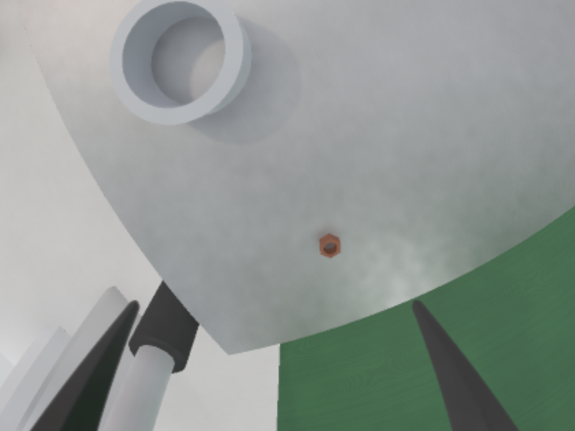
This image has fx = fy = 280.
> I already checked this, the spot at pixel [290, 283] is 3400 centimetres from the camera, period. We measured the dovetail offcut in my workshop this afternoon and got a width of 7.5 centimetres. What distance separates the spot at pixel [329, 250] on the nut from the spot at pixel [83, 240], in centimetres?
136.7 centimetres.
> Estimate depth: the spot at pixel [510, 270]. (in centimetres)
43.1 centimetres.
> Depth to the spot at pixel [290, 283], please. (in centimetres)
Roughly 28.8 centimetres. The 3400 centimetres figure must have the wrong number or unit.
